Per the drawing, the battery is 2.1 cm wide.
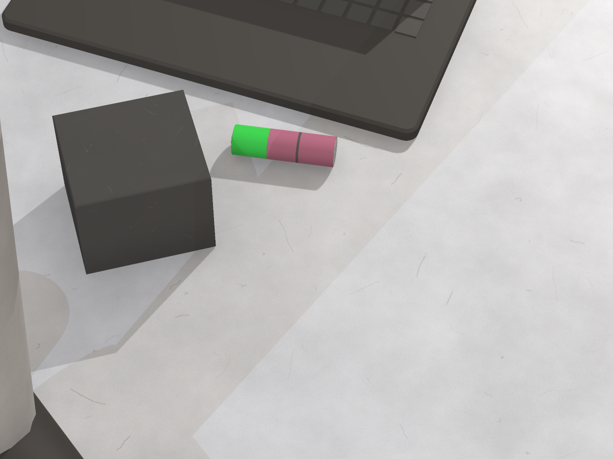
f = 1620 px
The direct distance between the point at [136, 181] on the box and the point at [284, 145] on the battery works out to 13.1 cm.
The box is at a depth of 101.6 cm.
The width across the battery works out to 2.1 cm.
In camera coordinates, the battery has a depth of 110.5 cm.
